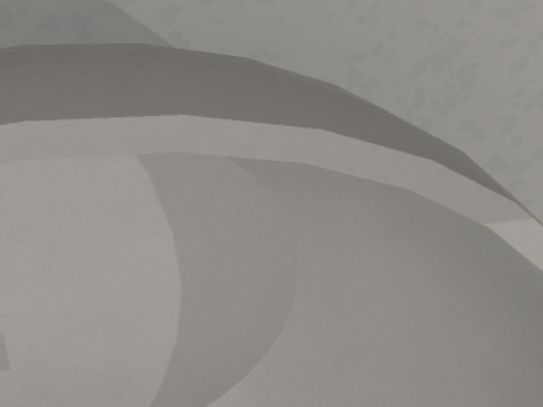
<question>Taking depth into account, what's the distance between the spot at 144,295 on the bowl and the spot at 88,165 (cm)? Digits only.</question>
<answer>2.3</answer>
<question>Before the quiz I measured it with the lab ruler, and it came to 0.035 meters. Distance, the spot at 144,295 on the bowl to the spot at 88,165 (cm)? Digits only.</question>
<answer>3.5</answer>
